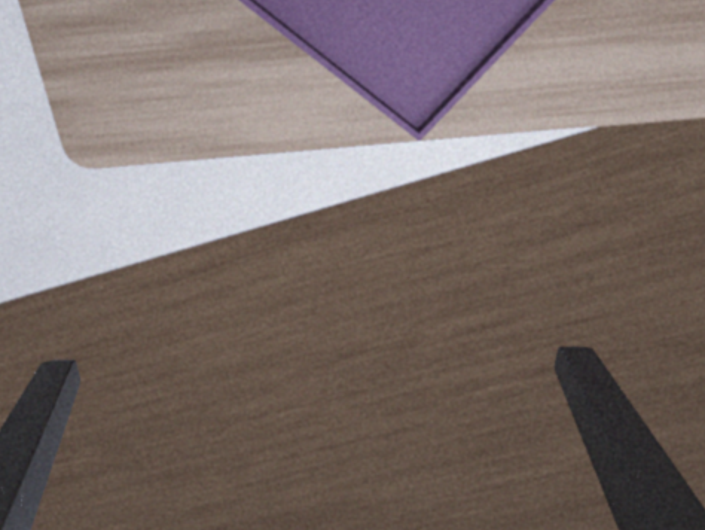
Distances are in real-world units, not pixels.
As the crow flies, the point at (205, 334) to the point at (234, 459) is 0.38 metres.
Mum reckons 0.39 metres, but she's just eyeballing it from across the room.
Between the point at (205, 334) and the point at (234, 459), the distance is 0.38 metres.
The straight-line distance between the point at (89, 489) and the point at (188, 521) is 0.26 metres.
